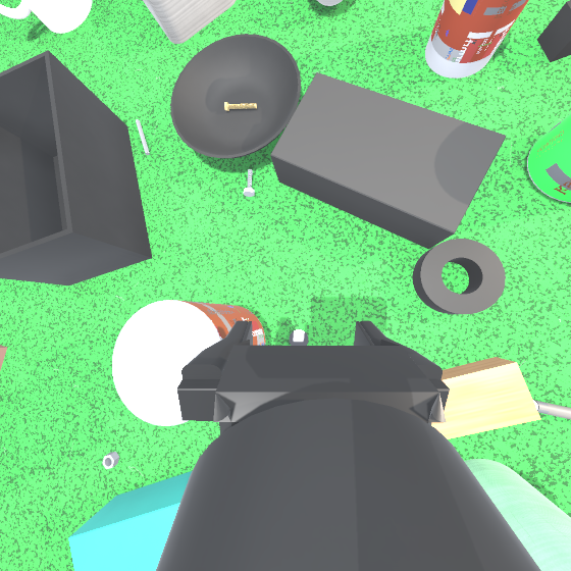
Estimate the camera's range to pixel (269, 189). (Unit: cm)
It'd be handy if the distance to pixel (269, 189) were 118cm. 26
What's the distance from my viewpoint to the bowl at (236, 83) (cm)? 28
